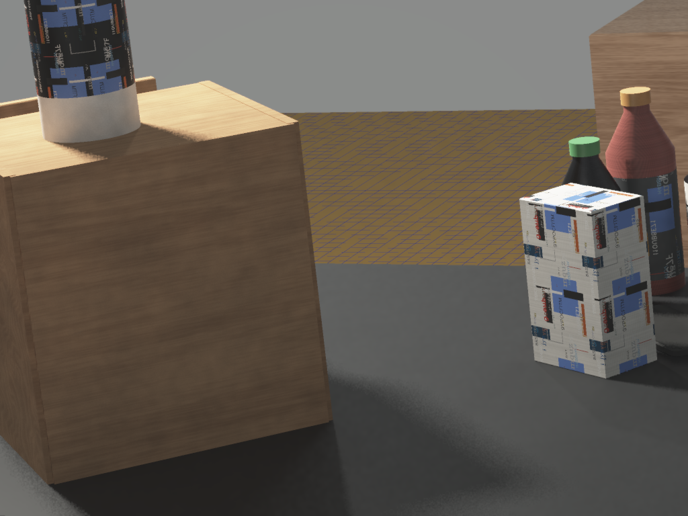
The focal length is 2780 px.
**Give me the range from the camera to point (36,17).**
About 2.42 meters

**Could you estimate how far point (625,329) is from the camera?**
About 2.53 meters

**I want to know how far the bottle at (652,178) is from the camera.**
About 2.73 meters

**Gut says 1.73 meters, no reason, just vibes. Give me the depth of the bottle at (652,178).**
About 2.73 meters

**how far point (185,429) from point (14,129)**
About 0.32 meters

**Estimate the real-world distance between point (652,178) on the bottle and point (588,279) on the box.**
About 0.26 meters

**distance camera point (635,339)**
About 2.54 meters

